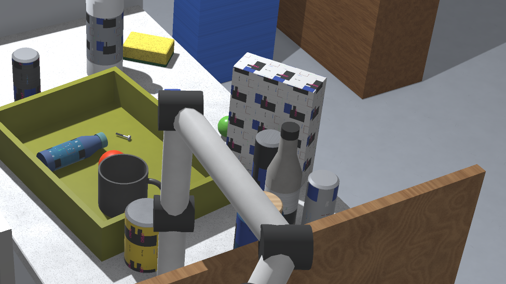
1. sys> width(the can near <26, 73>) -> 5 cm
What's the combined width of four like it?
It works out to 20 cm.
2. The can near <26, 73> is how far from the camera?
The camera is 203 cm from the can near <26, 73>.
